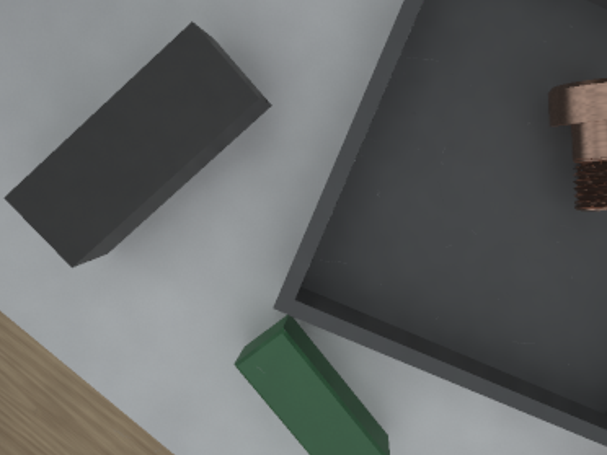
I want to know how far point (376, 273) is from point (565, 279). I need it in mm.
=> About 76 millimetres.
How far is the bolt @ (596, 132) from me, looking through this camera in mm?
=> Depth: 180 millimetres.
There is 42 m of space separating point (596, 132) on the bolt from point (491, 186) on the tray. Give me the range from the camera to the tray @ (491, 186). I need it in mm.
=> Maybe 207 millimetres.
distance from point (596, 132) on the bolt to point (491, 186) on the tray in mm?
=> Roughly 42 millimetres. The 42 m figure must have the wrong number or unit.
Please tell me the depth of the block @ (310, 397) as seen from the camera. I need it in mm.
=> 206 millimetres from the camera.
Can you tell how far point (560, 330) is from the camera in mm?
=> Somewhere near 212 millimetres.
